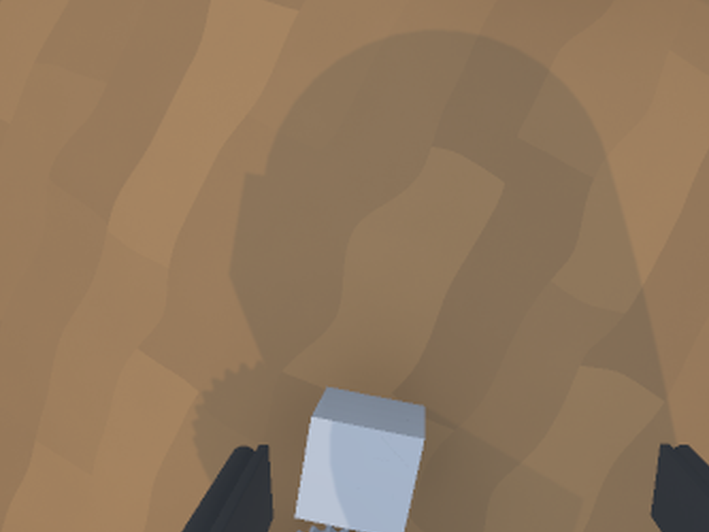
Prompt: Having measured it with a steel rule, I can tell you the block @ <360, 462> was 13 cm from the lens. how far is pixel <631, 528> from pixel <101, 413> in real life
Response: 12.8 cm

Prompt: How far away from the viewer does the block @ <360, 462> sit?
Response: 13 cm

